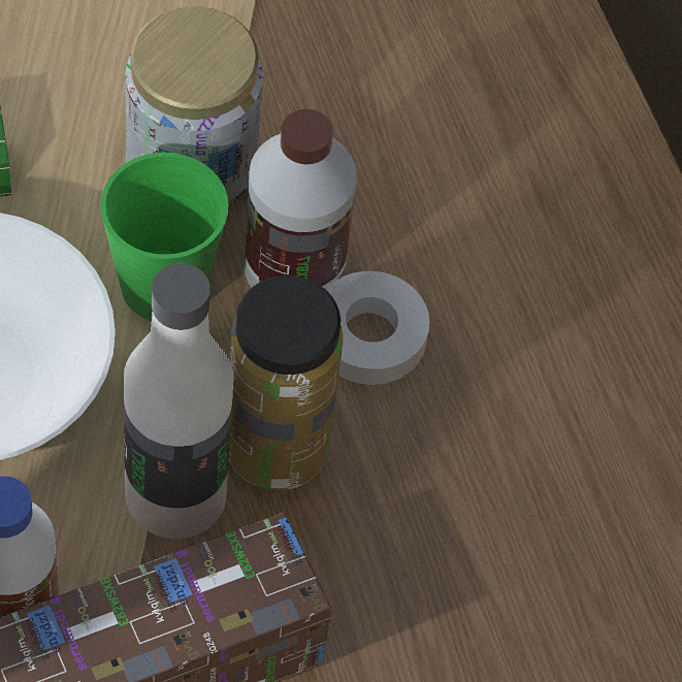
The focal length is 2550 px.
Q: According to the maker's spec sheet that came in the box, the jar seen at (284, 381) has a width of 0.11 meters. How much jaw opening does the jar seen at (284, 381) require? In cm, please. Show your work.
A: Physical span ≈ 11.0 cm (from the question)
So the width is 11.0 cm.
